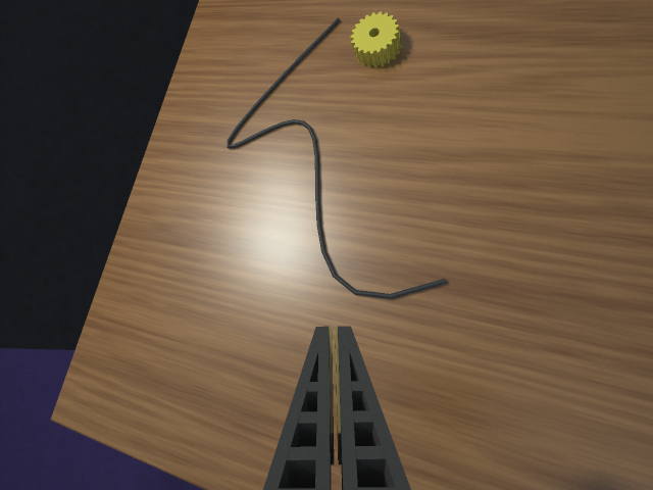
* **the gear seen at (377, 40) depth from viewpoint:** 35.4 cm
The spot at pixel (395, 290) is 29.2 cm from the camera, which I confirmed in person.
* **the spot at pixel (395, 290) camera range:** 29.2 cm
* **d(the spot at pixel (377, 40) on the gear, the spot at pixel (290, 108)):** 8.9 cm
